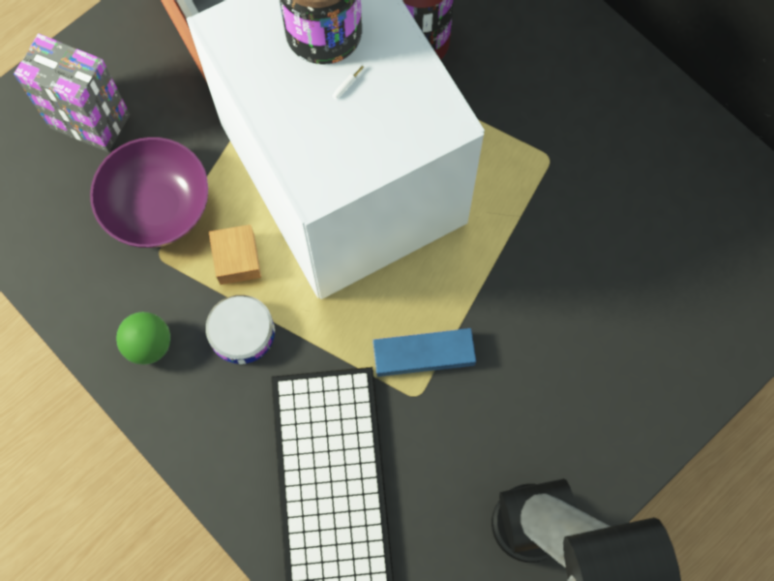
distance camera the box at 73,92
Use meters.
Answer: 1.37 m.
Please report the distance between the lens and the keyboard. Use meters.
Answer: 1.37 m.
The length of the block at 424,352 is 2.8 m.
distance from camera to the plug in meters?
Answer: 1.23 m.
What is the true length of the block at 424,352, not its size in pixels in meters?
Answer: About 0.13 m, going by the photo. Is 2.8 m a typo?
